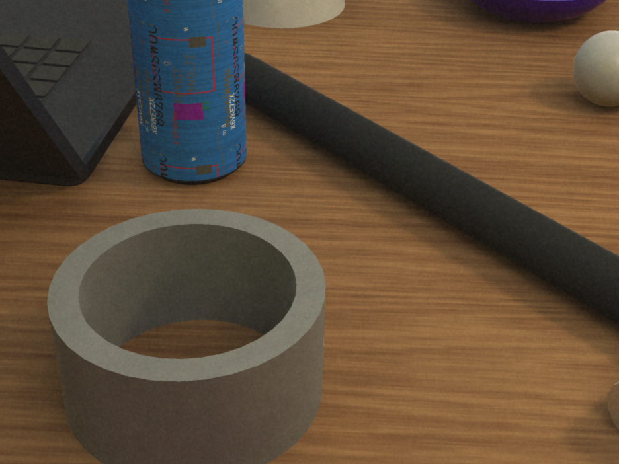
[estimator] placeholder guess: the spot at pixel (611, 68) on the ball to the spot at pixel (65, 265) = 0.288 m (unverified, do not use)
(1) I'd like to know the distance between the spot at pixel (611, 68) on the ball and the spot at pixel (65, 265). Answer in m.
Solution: roughly 0.327 m
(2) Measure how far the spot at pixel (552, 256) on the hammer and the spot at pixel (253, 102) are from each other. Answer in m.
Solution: roughly 0.201 m
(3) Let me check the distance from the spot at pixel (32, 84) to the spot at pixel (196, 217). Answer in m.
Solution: roughly 0.21 m
